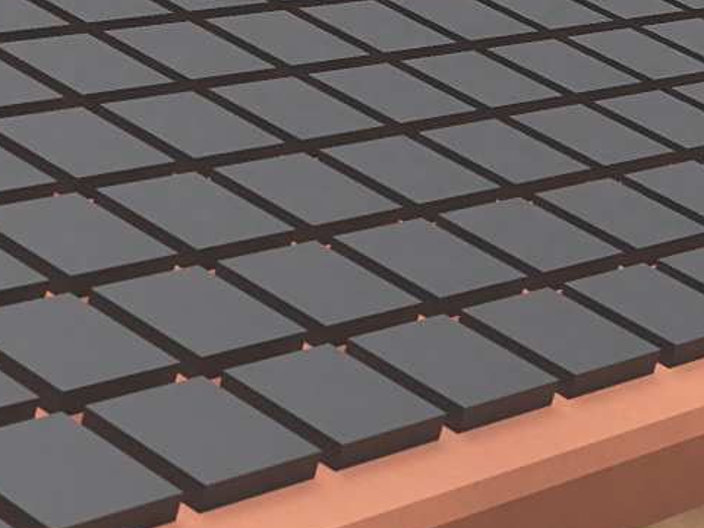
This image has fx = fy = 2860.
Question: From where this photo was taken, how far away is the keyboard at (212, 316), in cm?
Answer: 29.1 centimeters

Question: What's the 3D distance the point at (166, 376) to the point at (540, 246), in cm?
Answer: 6.8 centimeters

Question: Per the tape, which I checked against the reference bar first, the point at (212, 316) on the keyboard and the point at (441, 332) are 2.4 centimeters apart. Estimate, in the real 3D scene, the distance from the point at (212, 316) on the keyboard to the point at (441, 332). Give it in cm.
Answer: 2.4 centimeters

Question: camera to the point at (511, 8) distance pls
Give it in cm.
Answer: 38.8 centimeters

